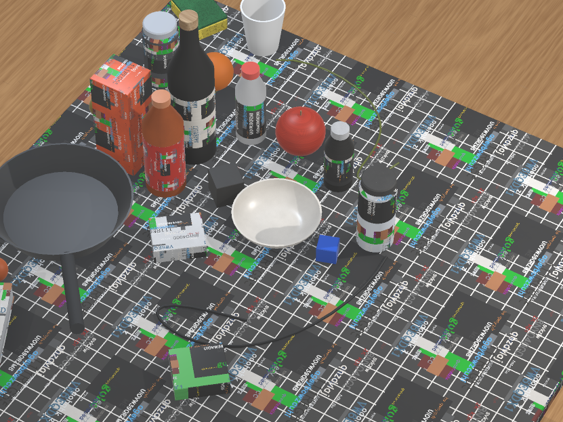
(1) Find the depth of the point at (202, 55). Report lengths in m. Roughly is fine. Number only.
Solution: 3
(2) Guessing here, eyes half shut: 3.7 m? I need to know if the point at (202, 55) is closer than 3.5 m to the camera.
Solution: Yes.
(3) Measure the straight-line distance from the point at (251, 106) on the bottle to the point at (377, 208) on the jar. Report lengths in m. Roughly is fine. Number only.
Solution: 0.3
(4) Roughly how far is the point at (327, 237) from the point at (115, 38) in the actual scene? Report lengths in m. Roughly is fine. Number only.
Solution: 1.7
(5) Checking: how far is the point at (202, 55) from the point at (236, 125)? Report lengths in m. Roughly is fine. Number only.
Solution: 0.2
